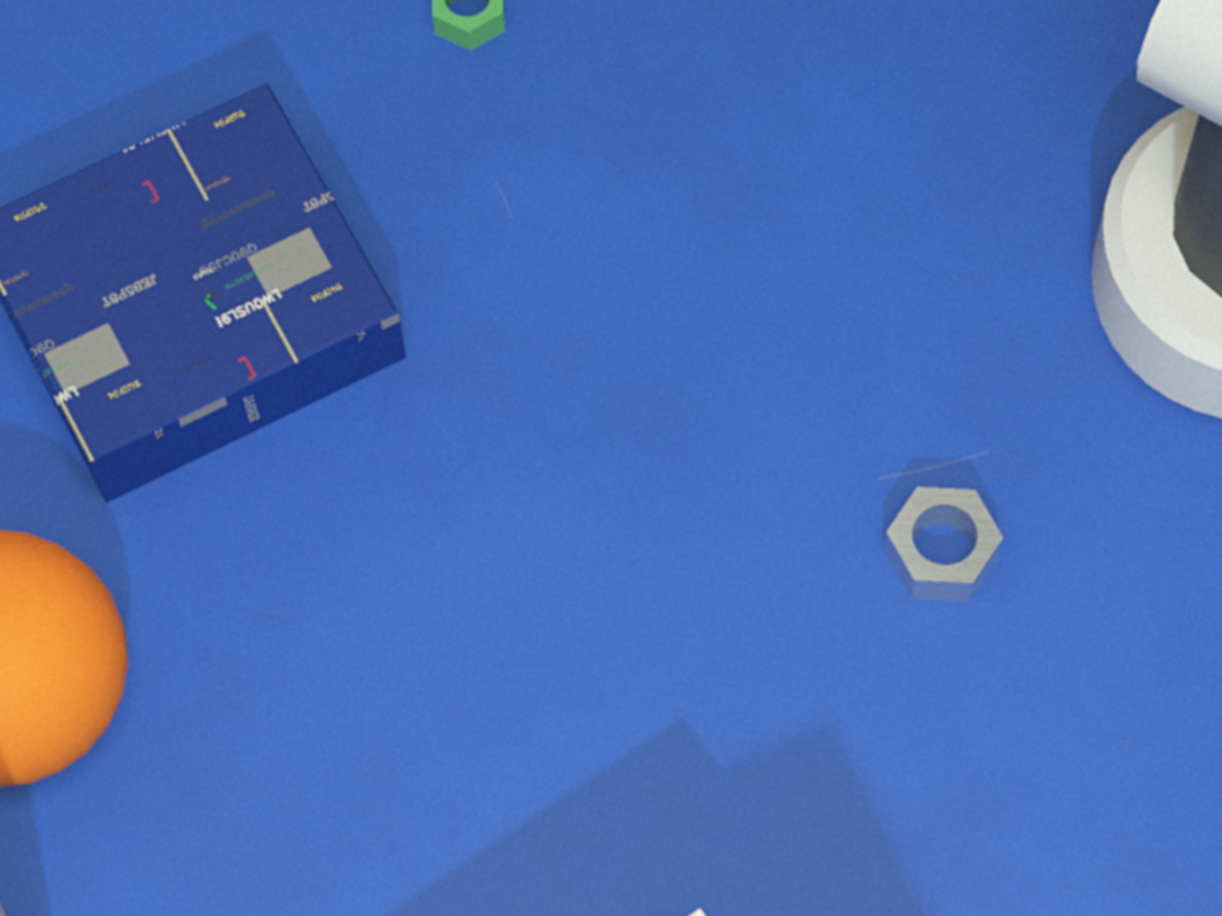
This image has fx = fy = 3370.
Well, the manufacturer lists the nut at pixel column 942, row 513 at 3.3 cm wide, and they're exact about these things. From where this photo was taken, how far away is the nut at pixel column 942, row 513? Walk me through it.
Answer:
True size: about 3.3 cm (from the question)
Endpoints: (886, 541), (1000, 547)
Size in pixels = sqrt((1000 - 886)^2 + (547 - 541)^2) = 114 px
Distance from the camera = focal length * true size / size in pixels = 3370 * 3.3 / 114 = 97.6 cm
